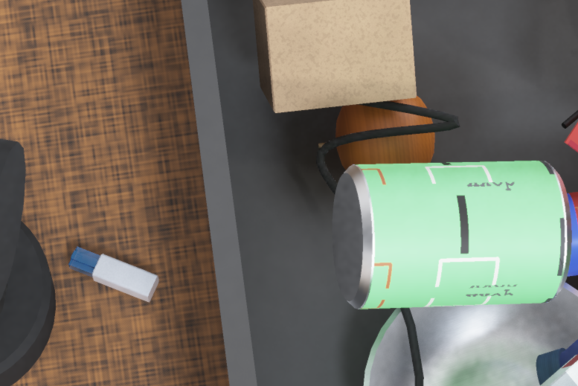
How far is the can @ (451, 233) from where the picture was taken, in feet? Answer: 4.5 feet.
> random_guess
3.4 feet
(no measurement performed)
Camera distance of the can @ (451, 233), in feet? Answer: 4.5 feet.
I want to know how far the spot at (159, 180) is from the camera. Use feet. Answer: 5.1 feet.
